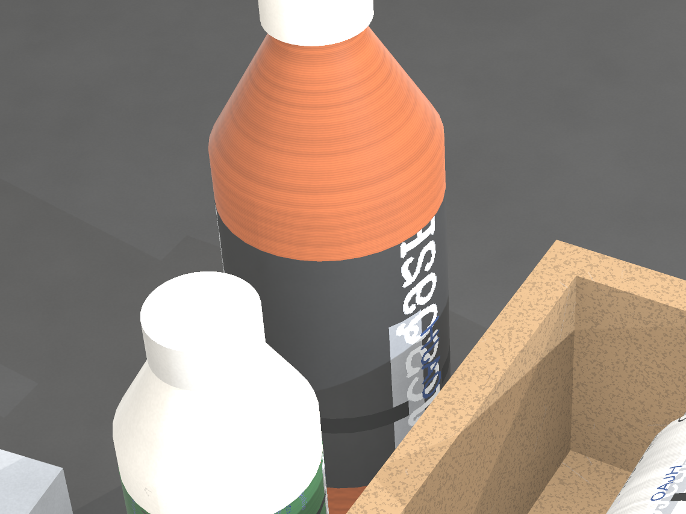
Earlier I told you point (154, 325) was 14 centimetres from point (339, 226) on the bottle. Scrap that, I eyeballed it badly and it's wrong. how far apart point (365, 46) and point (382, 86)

Roughly 1.2 centimetres

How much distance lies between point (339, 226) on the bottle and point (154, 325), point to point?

Roughly 6.4 centimetres

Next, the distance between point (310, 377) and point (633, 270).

Roughly 9.8 centimetres

